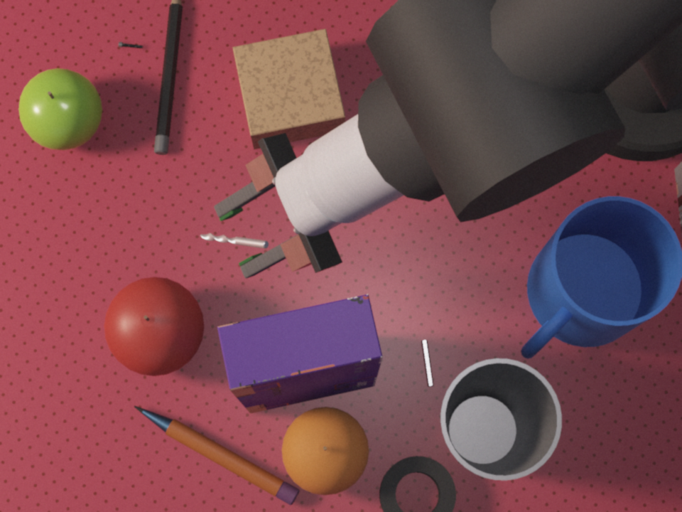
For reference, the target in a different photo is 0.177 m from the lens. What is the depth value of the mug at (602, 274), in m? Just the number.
0.95
